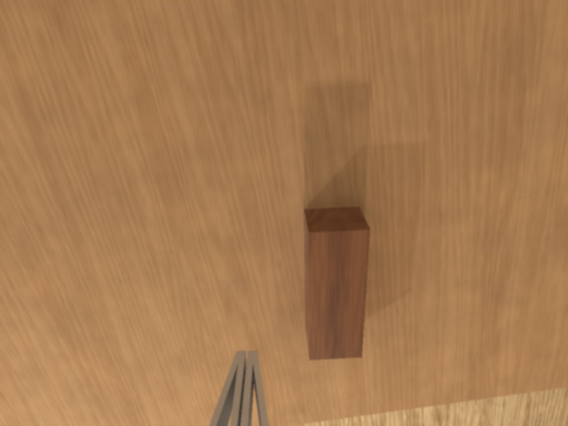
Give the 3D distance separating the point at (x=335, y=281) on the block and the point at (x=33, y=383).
32.6 centimetres.
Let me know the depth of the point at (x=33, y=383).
42.3 centimetres.
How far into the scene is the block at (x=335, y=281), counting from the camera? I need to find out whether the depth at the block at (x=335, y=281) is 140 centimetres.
33.6 centimetres.
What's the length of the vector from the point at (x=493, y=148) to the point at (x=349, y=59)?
13.7 centimetres.
